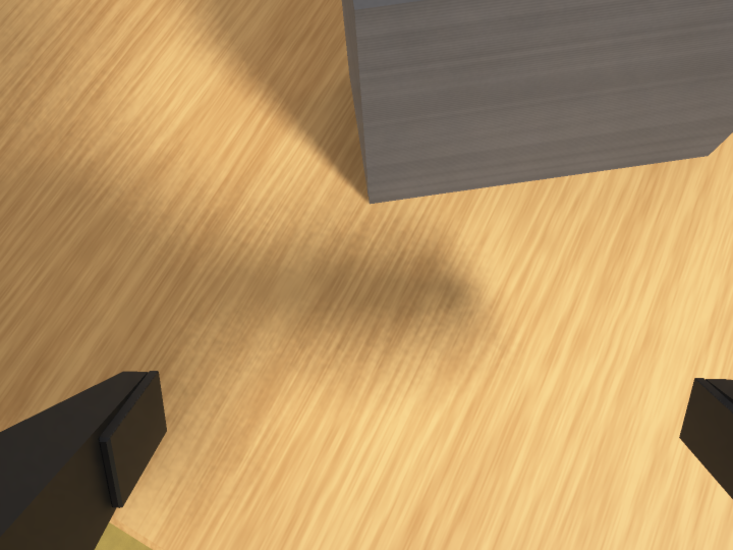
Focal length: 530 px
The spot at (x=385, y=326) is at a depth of 141 mm.
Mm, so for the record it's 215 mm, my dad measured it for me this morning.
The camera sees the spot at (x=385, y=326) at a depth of 215 mm.
